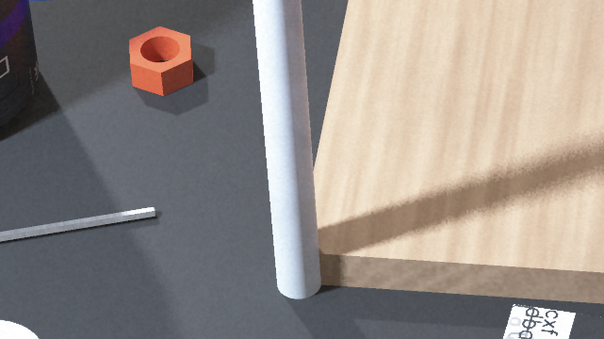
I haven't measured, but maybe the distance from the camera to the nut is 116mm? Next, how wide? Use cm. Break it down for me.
Depth ≈ 111.1 cm
Opposite edges: (130, 63), (191, 58)
Size in pixels = √((191 - 130)² + (63 - 58)²) = 61 px
Focal length ≈ 3520 px
Actual size = depth × size in pixels / focal length = 111.1 × 61 / 3520 = 1.9 cm
